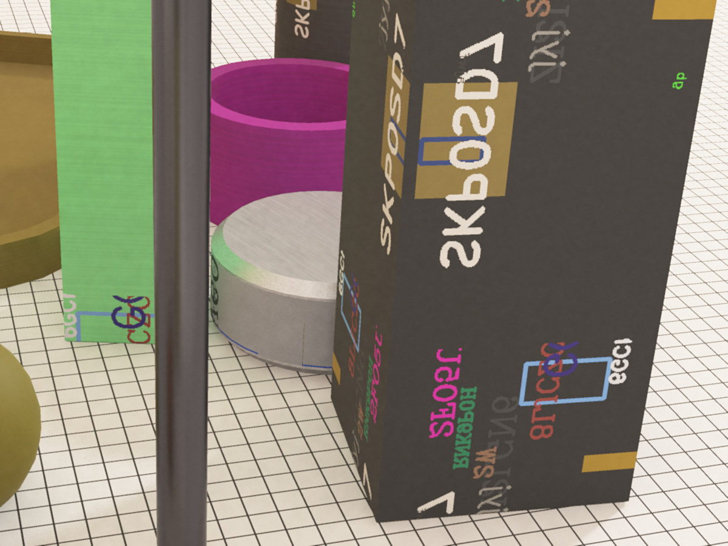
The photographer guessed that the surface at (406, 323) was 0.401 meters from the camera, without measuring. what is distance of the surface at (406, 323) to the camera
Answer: I'd say 0.361 meters.
